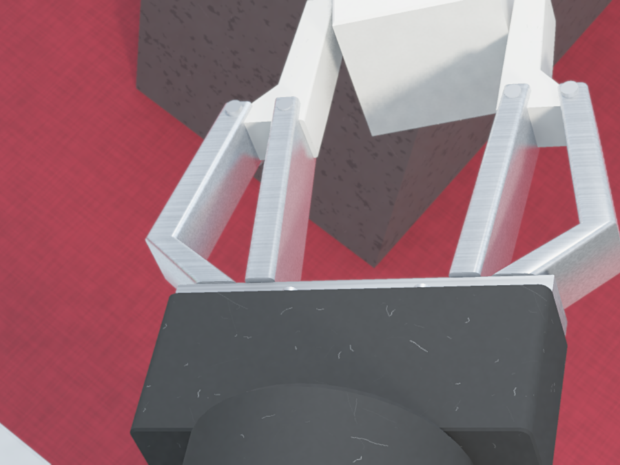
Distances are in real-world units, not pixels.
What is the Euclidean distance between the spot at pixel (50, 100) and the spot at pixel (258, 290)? About 52.2 inches.
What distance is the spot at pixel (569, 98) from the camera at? About 19.6 inches.
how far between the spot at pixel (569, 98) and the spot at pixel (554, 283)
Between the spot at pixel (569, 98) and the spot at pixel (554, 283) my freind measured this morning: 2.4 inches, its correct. 2.4 inches.
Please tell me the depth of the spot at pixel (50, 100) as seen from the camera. About 71.4 inches.
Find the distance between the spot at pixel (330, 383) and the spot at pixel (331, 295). About 1.1 inches.
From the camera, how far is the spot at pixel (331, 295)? About 18.9 inches.
